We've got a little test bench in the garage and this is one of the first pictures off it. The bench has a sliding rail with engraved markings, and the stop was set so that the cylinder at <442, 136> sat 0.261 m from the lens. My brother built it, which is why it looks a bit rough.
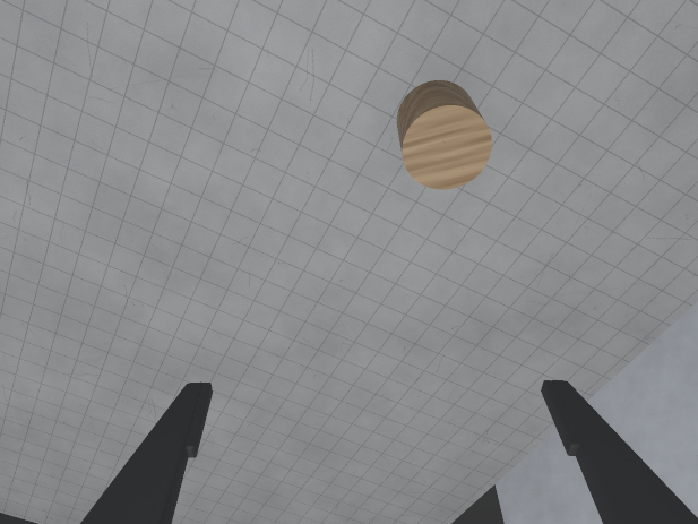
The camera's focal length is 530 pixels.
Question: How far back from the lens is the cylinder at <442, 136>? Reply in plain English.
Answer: The z-distance from the camera to the cylinder at <442, 136> is 0.261 m.

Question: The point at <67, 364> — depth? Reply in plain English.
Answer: Relative to the camera, the point at <67, 364> sits at a depth of 0.416 m.

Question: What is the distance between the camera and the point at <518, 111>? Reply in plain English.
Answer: In camera coordinates, the point at <518, 111> has a depth of 0.299 m.

